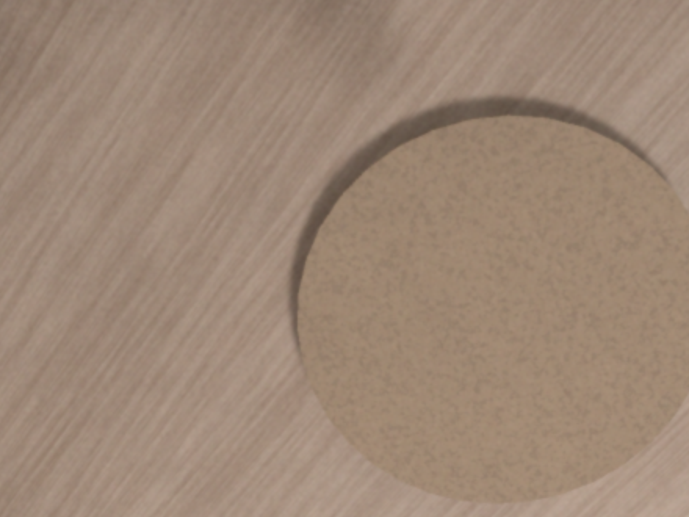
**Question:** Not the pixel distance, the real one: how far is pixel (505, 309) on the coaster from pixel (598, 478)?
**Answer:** 0.054 m

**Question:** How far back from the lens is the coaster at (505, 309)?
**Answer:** 0.167 m

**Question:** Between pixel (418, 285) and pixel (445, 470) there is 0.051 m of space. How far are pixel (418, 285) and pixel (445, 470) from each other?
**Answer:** 0.051 m

